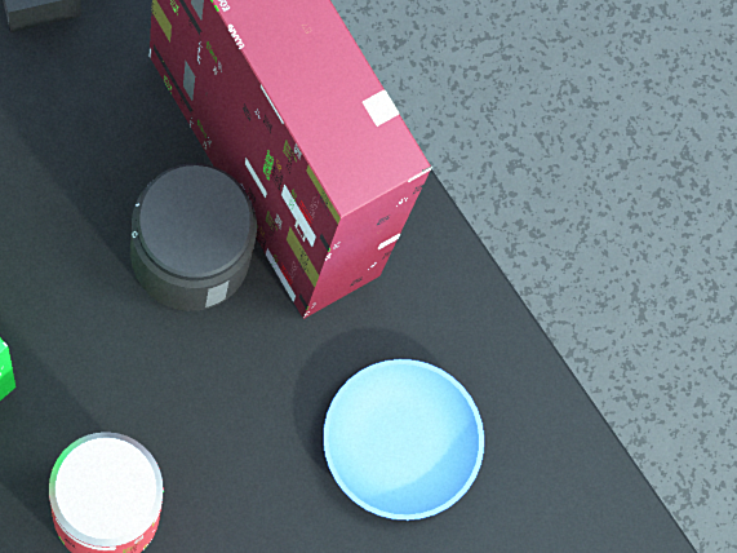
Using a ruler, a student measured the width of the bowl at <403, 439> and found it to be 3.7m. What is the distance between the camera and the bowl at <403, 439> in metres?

1.8m

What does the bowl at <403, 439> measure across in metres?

It looks closer to 0.1m, so I'd double-check that 3.7m.

